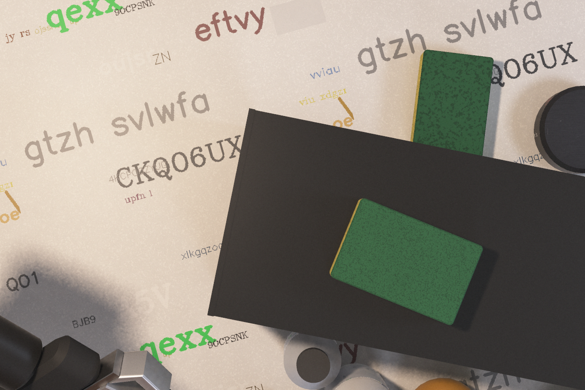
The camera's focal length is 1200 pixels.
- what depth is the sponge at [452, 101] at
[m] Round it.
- The distance from the camera to the sponge at [452, 101] is 1.16 m.
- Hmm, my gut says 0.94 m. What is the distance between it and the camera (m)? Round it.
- The sponge at [452, 101] has a depth from the camera of 1.16 m.
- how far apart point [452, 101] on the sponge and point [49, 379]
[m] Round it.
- Taking depth into account, point [452, 101] on the sponge and point [49, 379] are 0.52 m apart.
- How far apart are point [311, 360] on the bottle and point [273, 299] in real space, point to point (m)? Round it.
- A string stretched from point [311, 360] on the bottle to point [273, 299] would measure 0.12 m.
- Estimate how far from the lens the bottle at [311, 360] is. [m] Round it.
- Along the camera's viewing axis, the bottle at [311, 360] is 1.06 m out.
